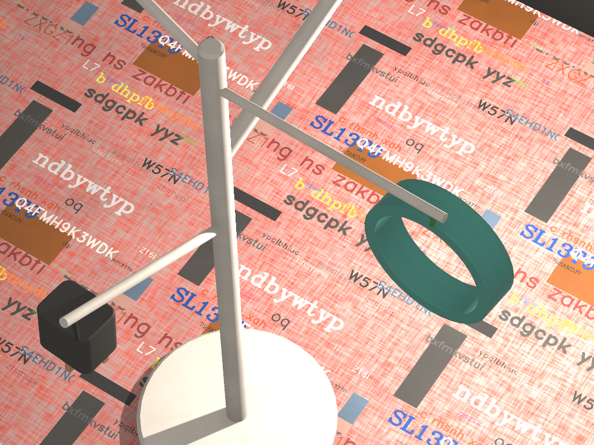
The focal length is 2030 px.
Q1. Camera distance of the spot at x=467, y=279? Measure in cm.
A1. 162.2 centimeters

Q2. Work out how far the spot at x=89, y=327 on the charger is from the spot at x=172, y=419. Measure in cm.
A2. 31.2 centimeters

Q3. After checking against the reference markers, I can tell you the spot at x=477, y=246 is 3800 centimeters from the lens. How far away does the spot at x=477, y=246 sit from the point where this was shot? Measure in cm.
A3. That 3800 centimeters doesn't fit this picture. I'd estimate 114.5 centimeters.

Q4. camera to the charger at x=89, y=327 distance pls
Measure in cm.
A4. 124 centimeters

